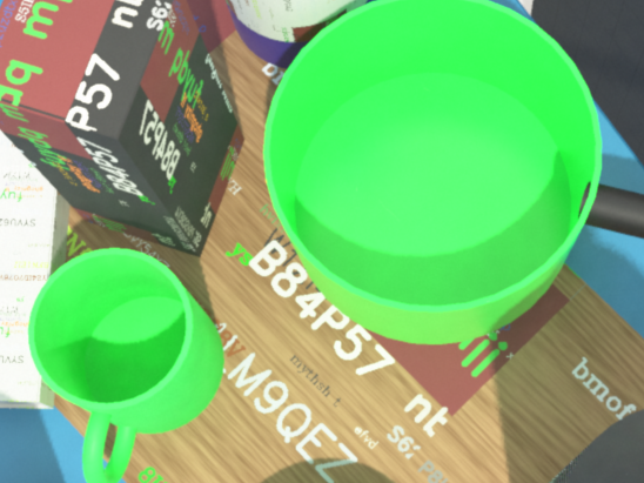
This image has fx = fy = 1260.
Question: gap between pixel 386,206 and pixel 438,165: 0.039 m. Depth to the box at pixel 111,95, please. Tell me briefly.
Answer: 0.546 m.

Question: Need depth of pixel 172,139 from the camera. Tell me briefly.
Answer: The depth is 0.612 m.

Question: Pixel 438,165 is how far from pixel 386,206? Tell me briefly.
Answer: It comes to 0.039 m.

